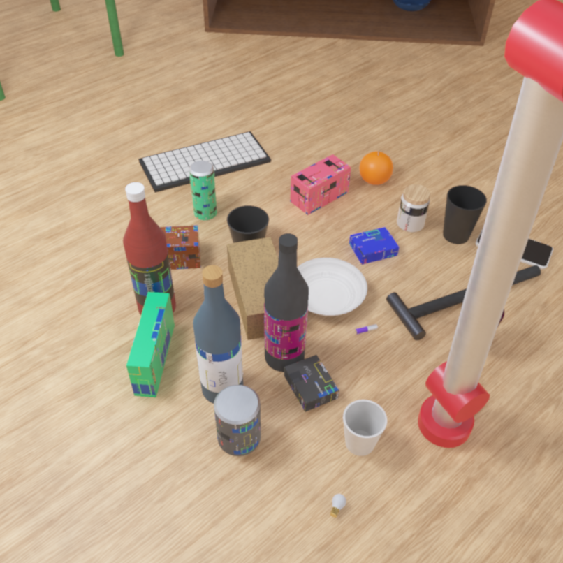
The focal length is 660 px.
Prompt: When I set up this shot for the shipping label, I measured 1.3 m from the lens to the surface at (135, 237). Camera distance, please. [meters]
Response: 1.3 m

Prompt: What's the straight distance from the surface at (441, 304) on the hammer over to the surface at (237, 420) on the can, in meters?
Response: approximately 0.577 m

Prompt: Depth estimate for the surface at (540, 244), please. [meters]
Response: approximately 1.642 m

